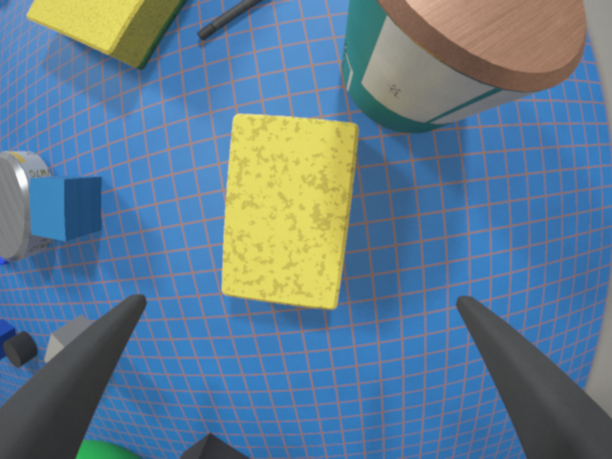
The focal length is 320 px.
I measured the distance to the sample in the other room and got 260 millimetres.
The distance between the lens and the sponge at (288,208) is 149 millimetres.
